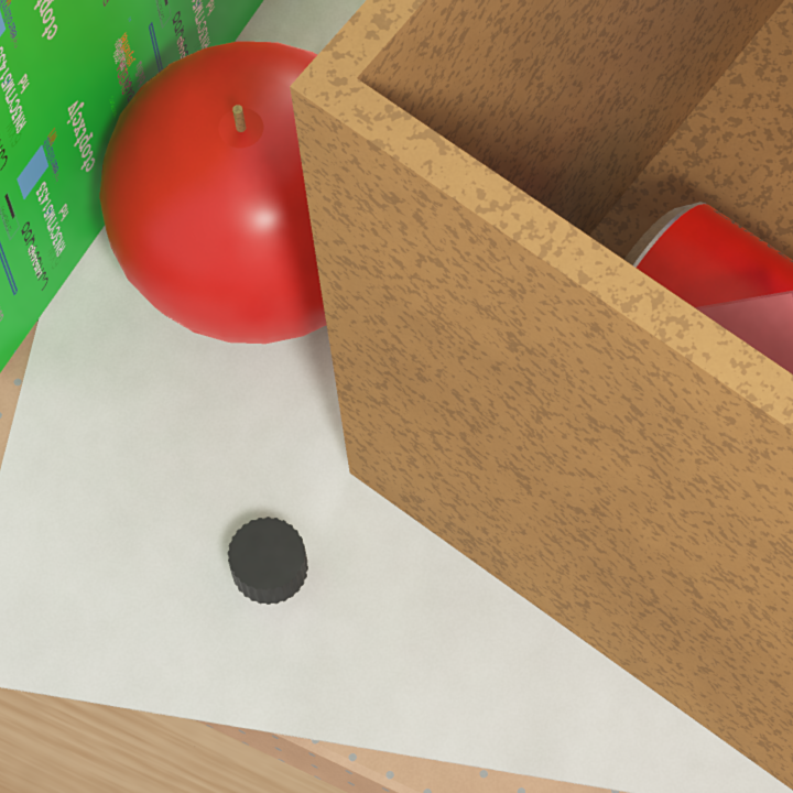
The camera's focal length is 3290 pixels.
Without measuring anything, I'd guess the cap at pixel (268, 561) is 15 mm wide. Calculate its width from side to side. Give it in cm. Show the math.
Depth ≈ 86.4 cm
Opposite edges: (230, 570), (305, 551)
Apparent size = √((305 − 230)² + (570 − 551)²) = 77 px
True size = depth × apparent size / focal length = 86.4 × 77 / 3290 = 2.0 cm
